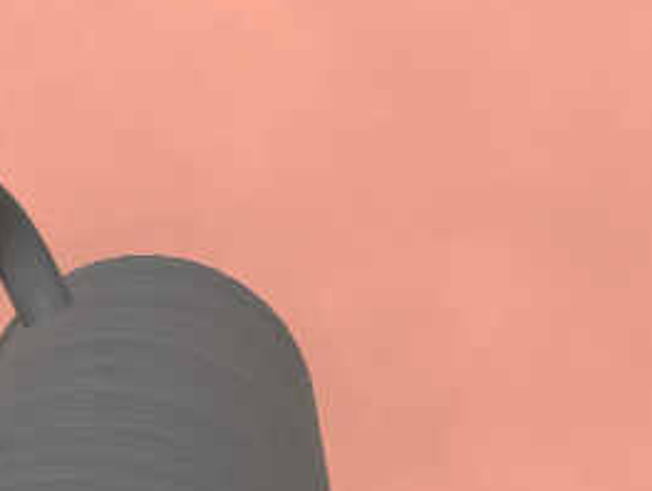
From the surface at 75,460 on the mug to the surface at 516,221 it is 12.2 cm.
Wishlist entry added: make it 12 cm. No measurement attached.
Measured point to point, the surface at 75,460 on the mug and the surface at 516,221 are 12.2 cm apart.
